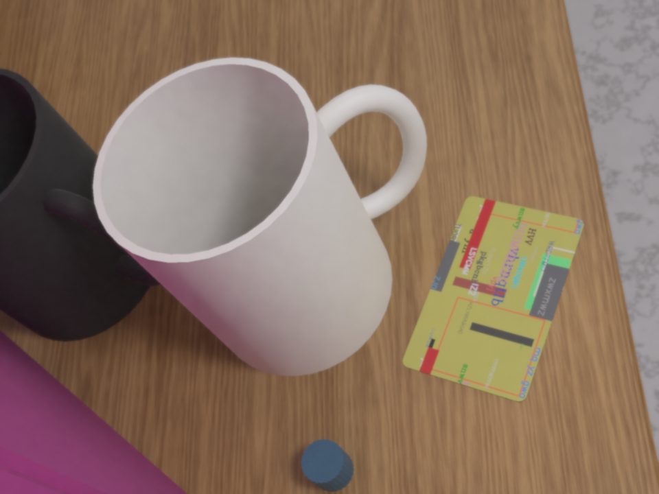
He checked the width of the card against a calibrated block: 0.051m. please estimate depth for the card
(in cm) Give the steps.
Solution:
Physical size ~ 5.1 cm, as given
Edges: (437, 274), (554, 313)
Size in the image = sqrt((554 - 437)**2 + (313 - 274)**2) = 123 px
Focal length ~ 880 px
Depth = focal length * physical size / size in the image = 880 * 5.1 / 123 = 36.5 cm
